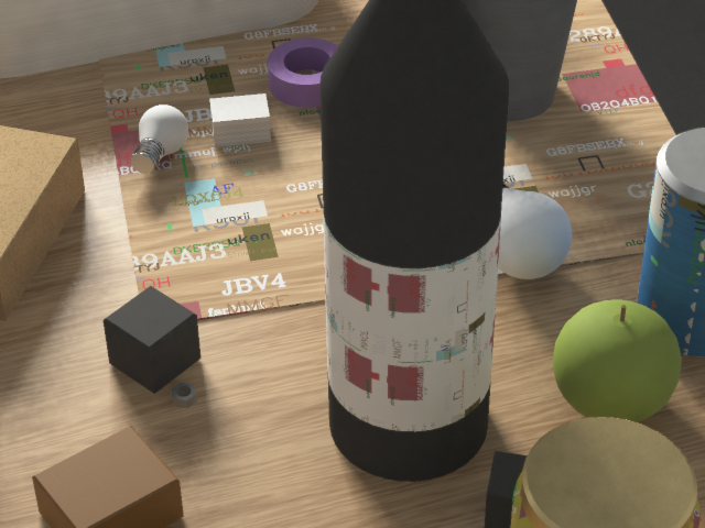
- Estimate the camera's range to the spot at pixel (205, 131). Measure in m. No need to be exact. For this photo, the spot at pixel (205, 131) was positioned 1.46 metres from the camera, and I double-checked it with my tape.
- 1.46 metres
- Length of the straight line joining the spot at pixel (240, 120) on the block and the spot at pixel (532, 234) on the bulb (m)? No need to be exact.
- 0.29 metres
